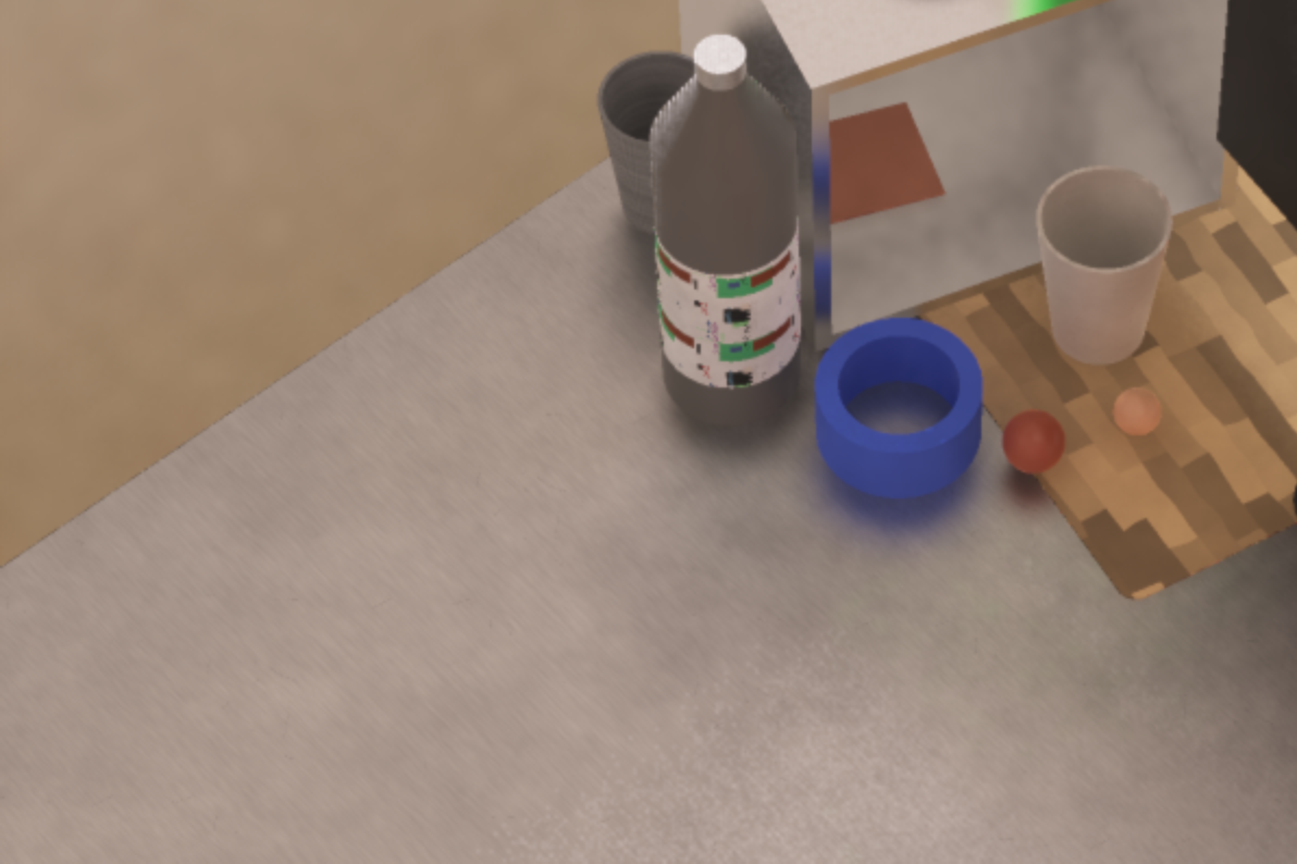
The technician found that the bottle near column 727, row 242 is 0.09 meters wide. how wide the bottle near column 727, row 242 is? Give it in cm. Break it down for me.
Real size ≈ 9.0 cm, as given
So the width is 9.0 cm.
